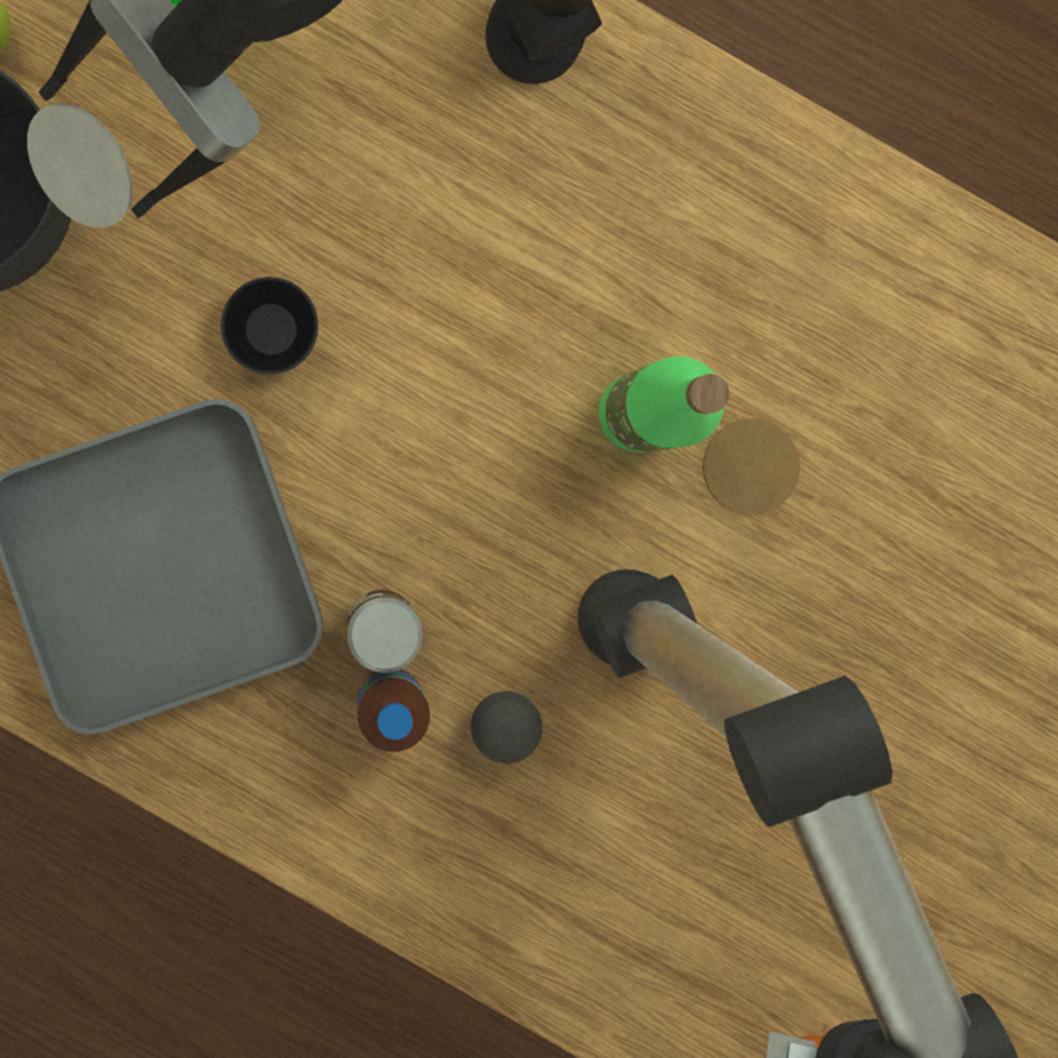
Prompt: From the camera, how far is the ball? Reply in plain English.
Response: Its depth is about 1.49 m.

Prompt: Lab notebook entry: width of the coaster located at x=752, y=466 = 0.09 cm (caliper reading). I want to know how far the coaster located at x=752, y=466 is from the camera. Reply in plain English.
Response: 1.56 m.

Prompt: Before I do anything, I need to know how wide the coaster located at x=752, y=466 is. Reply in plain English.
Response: That 0.09 cm doesn't fit this picture. I'd estimate 0.09 m.

